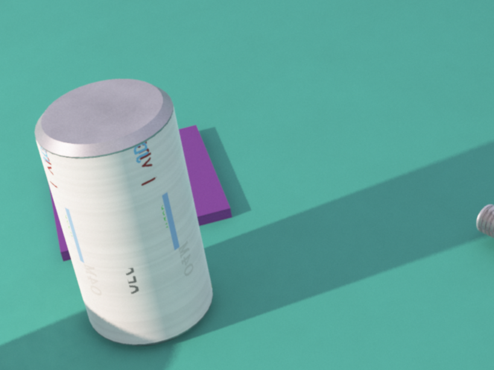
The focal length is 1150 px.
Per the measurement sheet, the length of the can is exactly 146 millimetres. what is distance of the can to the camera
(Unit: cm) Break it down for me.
True size ≈ 14.6 cm, as given
Opposite edges: (96, 82), (151, 344)
Apparent size = sqrt((151 - 96)^2 + (344 - 82)^2) = 268 px
Depth = focal length * true size / apparent size = 1150 * 14.6 / 268 = 62.6 cm
